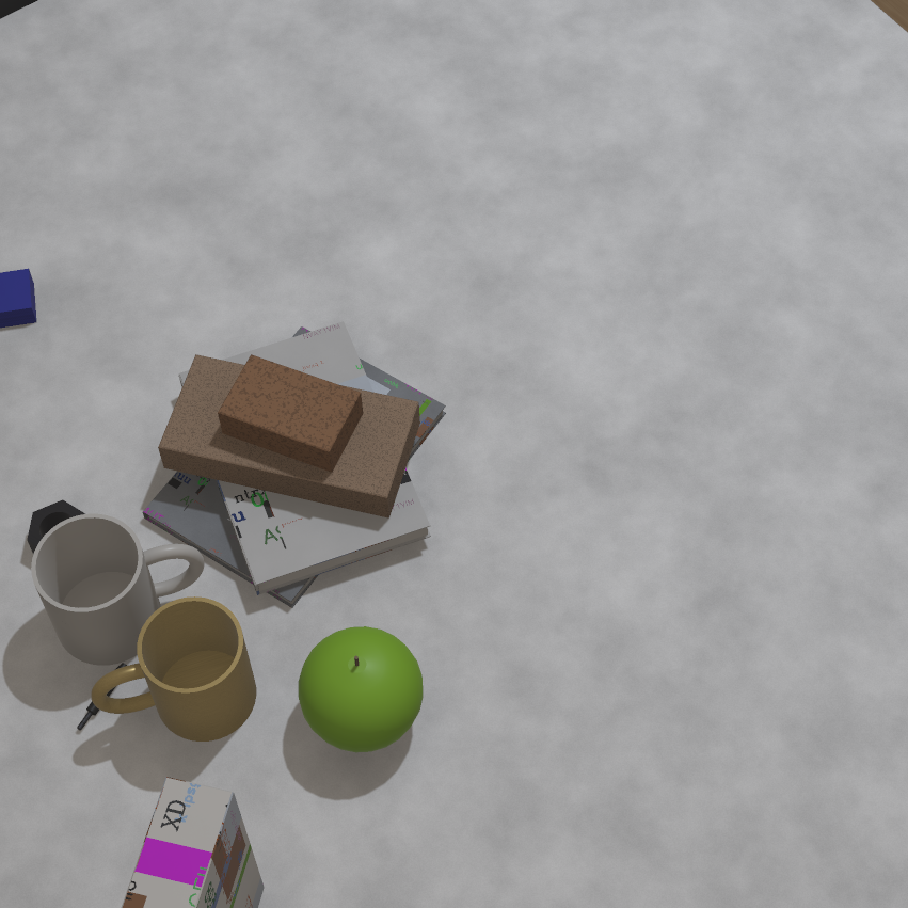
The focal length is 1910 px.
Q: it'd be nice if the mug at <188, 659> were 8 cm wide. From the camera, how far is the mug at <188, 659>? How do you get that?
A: True size ≈ 8.3 cm
Endpoints: (136, 648), (256, 689)
Apparent size = √((256 − 136)² + (689 − 648)²) = 127 px
Depth = focal length × true size ÷ apparent size = 1910 × 8.3 ÷ 127 = 124.8 cm
